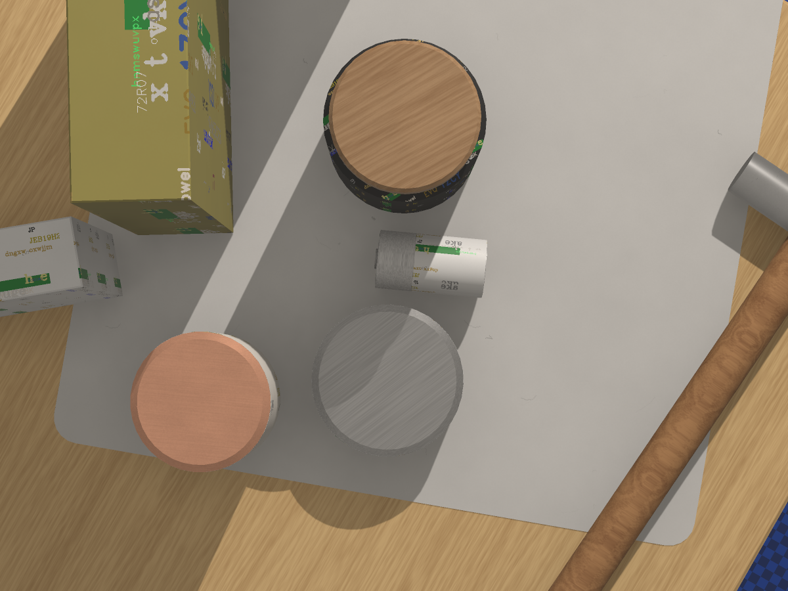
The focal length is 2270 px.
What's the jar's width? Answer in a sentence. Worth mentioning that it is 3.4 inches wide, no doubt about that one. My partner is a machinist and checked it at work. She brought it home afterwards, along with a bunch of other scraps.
The physical width of the jar comes out to 3.4 inches.

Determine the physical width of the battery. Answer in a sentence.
The battery measures 1.3 inches across.

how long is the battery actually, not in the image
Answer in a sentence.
The span of the battery along its longest direction is 2.5 inches.

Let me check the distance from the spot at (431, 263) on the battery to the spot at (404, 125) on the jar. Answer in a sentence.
The spot at (431, 263) on the battery and the spot at (404, 125) on the jar are 4.6 inches apart.

